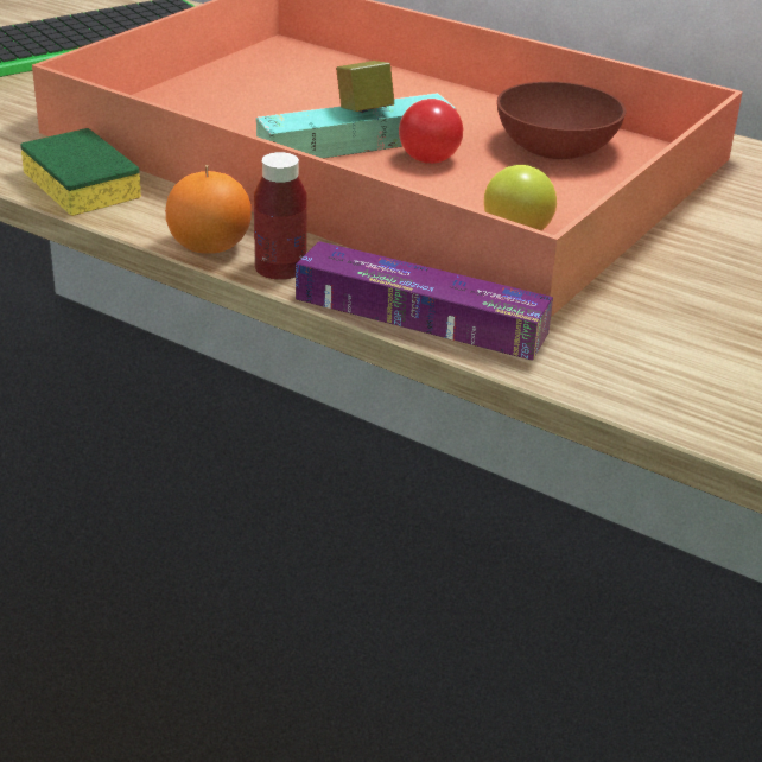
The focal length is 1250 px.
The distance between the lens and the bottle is 1035 mm.
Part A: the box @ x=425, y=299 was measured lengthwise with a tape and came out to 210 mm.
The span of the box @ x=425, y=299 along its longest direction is 210 mm.
